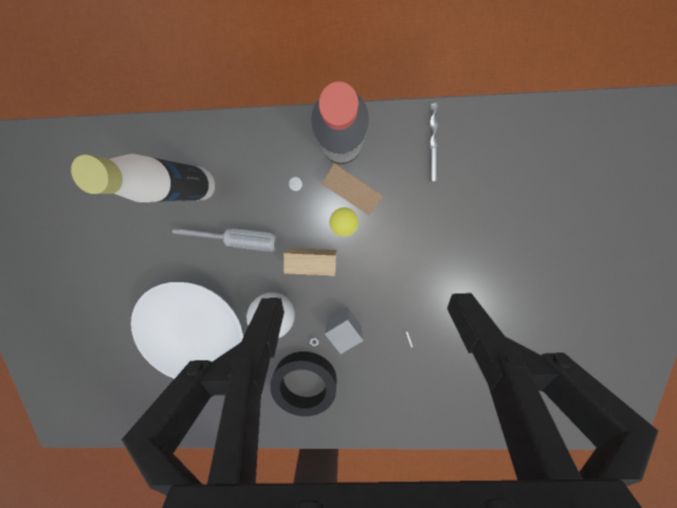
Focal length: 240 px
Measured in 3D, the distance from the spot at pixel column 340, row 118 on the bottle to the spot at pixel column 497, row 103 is 25cm.
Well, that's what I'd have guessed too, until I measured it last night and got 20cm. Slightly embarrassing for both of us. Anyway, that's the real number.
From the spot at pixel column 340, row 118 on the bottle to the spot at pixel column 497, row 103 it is 20cm.
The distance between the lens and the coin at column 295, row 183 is 27cm.
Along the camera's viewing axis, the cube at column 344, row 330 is 28cm out.
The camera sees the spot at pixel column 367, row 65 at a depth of 72cm.
